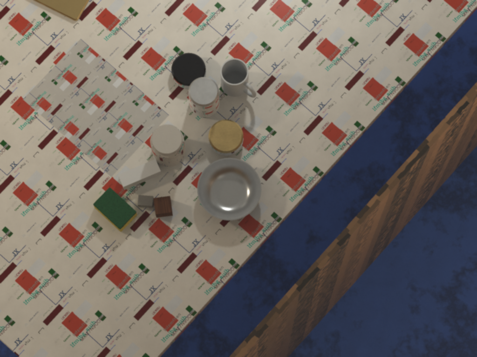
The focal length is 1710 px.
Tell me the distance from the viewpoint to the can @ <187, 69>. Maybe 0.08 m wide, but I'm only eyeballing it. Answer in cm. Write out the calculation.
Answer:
Real size ~ 8.5 cm
Endpoints: (173, 79), (201, 59)
Size in pixels = sqrt((201 - 173)**2 + (79 - 59)**2) = 34 px
Depth = focal length * real size / size in pixels = 1710 * 8.5 / 34 = 427.5 cm
